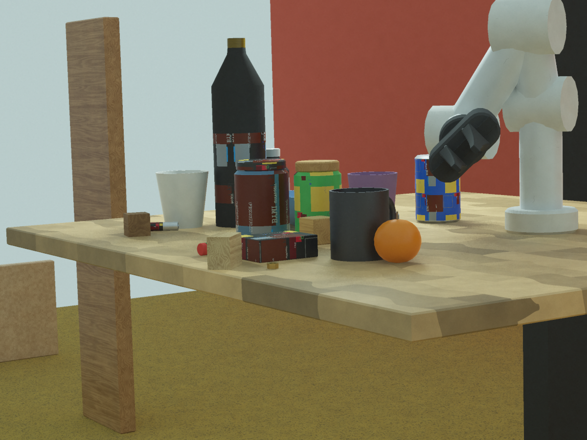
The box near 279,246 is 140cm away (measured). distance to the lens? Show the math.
Distance = 140.0 cm, as given
No estimate is needed, so the answer is 140.0 cm.
